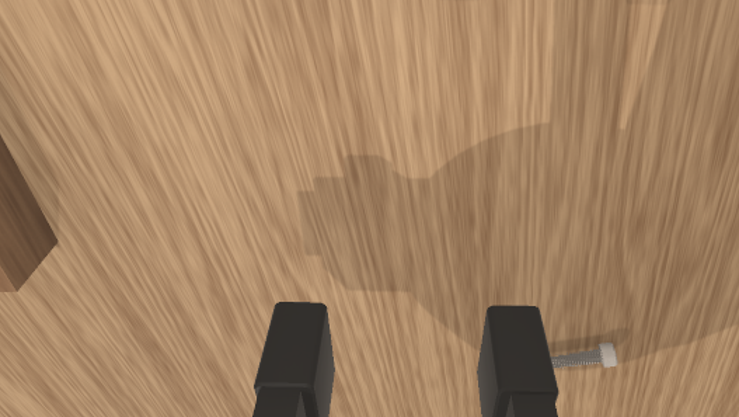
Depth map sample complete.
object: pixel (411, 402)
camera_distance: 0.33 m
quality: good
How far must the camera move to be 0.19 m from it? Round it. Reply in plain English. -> Going by the figure you gave, it's 0.14 m.
